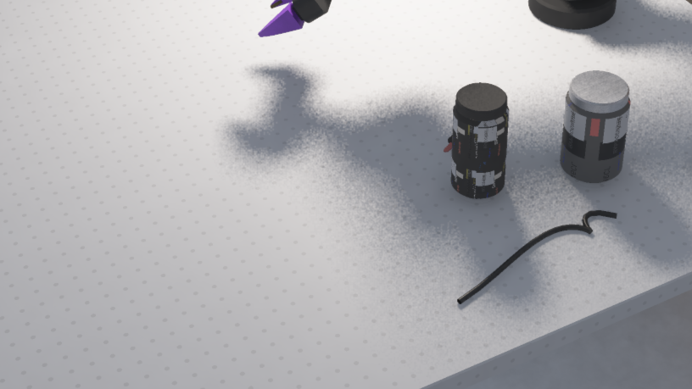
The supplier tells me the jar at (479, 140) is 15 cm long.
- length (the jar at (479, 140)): 15 cm.
